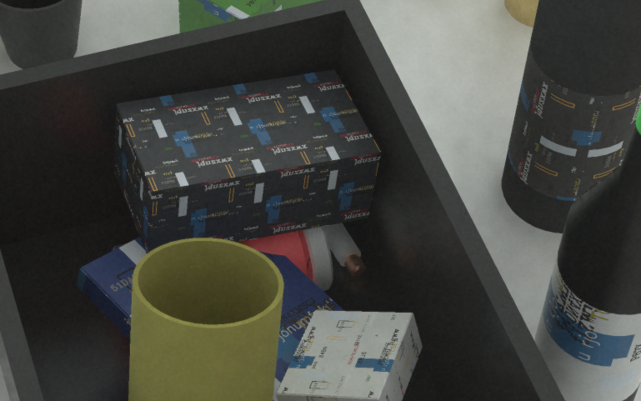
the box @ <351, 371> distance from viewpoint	1007 millimetres.
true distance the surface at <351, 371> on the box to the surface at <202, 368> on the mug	135 millimetres.
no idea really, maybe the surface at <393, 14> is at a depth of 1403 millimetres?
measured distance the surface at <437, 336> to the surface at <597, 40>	224 millimetres.
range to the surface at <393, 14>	1372 millimetres.
